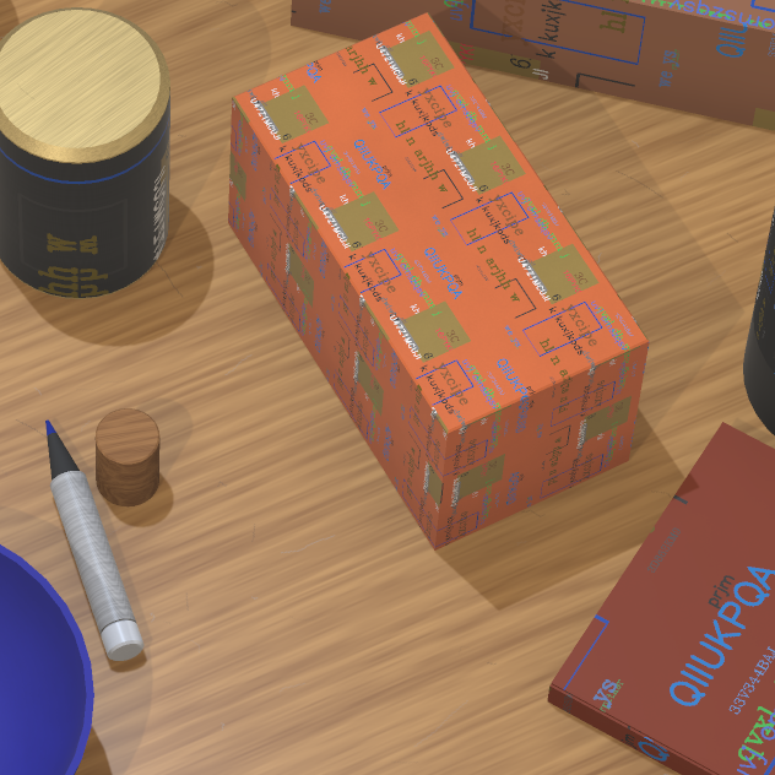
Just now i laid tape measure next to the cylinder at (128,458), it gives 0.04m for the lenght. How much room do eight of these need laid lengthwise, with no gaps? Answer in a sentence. That comes to 0.32m.
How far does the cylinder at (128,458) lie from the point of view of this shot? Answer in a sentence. It's 1.91m away.
